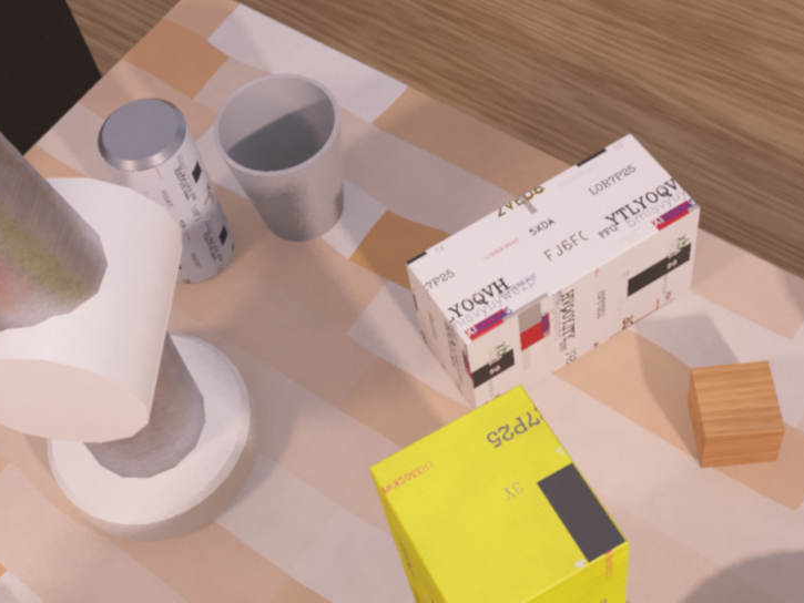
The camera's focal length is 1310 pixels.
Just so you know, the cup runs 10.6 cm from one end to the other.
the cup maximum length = 10.6 cm.
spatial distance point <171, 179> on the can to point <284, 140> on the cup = 12 cm.
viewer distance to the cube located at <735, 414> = 70.2 cm.
